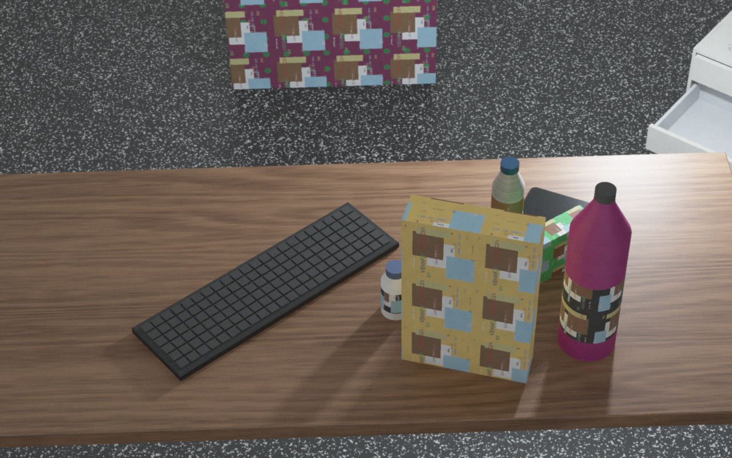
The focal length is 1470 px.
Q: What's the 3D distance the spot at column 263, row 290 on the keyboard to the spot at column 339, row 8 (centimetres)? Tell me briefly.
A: Around 180 centimetres, point to point.
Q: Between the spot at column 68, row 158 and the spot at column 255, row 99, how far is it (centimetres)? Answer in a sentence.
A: That's roughly 55 centimetres.
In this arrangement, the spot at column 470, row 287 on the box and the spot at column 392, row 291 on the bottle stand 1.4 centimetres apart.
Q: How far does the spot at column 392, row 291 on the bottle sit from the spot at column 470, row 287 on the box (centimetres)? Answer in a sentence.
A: Roughly 19 centimetres. The 1.4 centimetres figure must have the wrong number or unit.
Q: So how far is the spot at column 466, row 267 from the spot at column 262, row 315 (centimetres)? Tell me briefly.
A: Looks like 38 centimetres.
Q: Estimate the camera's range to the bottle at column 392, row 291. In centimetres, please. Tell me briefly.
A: 224 centimetres.
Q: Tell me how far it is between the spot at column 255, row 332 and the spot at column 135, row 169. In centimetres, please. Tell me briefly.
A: About 175 centimetres apart.
